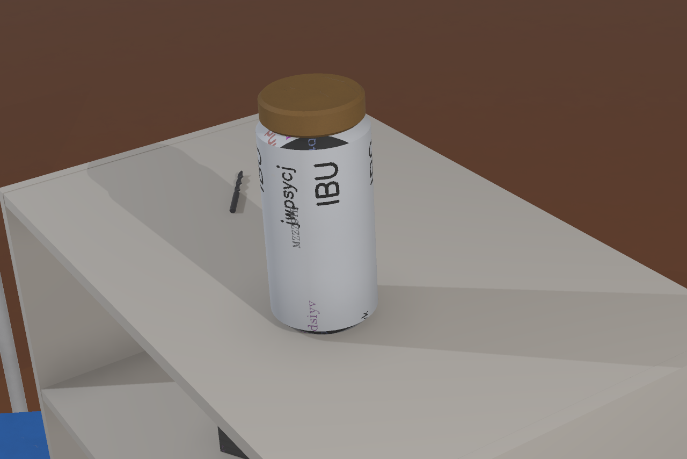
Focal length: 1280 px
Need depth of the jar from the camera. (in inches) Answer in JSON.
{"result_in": 26.8}
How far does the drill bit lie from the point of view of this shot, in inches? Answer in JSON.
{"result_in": 34.8}
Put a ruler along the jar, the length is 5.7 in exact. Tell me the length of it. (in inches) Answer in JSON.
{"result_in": 5.7}
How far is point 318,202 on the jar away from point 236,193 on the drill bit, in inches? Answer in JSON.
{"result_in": 8.3}
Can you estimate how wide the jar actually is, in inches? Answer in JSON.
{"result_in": 2.4}
